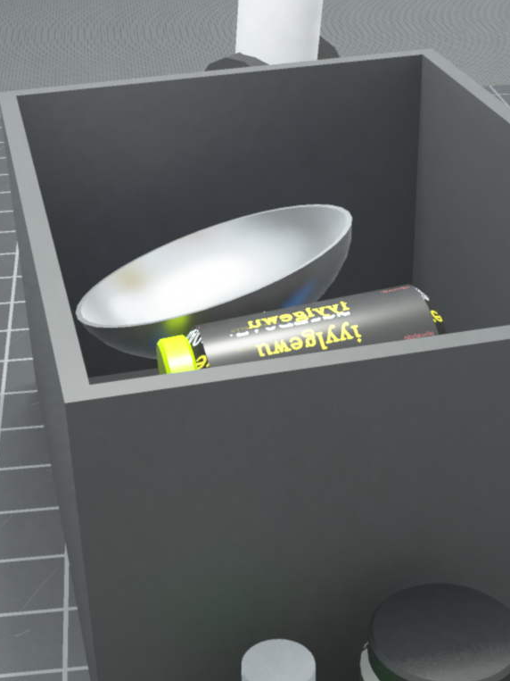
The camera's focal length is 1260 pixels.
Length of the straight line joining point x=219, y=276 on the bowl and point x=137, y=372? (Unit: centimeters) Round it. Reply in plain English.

Just about 17 cm.

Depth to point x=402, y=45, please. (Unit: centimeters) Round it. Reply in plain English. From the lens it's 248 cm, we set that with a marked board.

That's 248 cm.

